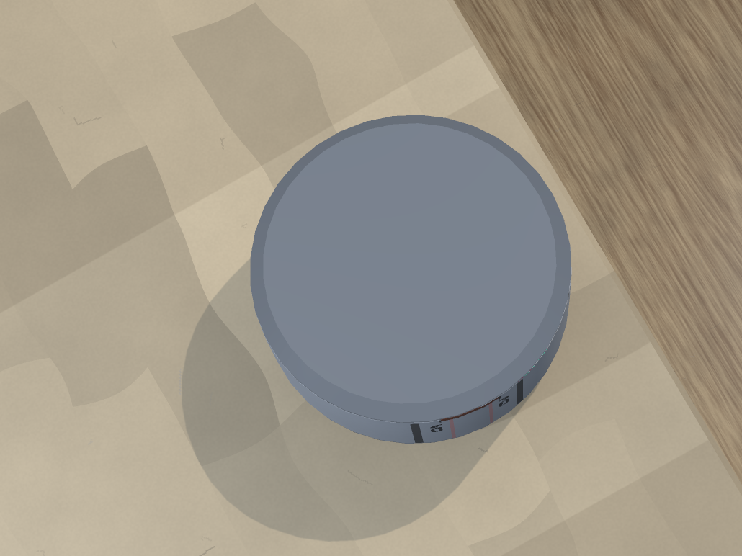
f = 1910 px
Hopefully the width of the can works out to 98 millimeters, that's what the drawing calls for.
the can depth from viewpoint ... 499 millimeters.
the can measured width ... 84 millimeters.
